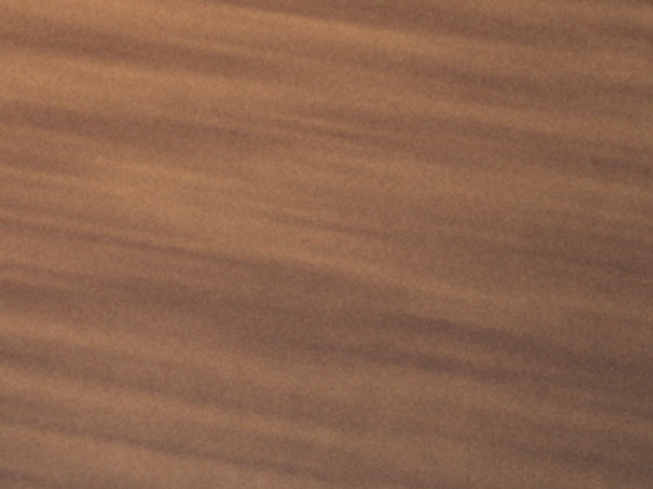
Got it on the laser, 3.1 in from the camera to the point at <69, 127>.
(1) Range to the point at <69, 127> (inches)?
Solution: 3.1 in
